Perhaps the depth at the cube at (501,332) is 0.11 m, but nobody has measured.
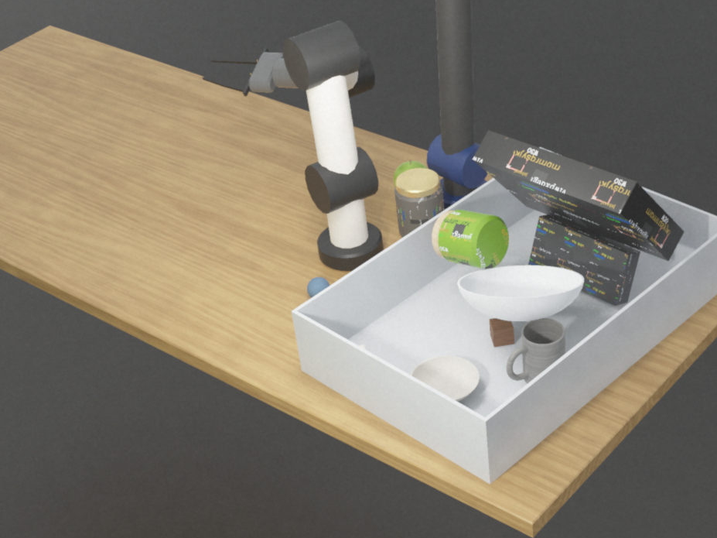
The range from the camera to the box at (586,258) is 2.25 m.
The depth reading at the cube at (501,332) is 2.18 m.
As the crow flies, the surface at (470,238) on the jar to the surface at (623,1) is 2.9 m.
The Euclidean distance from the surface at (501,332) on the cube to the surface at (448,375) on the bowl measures 0.11 m.
